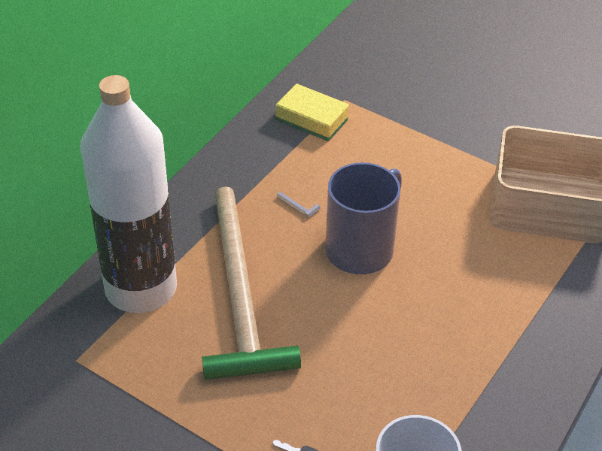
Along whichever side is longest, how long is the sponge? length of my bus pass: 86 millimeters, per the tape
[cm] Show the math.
Distance from the camera ≈ 155.3 cm
Edge pixels: (280, 99), (342, 124)
Size in the image = sqrt((342 - 280)^2 + (124 - 99)^2) = 67 px
Focal length ≈ 1110 px
Real size = distance from the camera * size in the image / focal length = 155.3 * 67 / 1110 = 9.4 cm
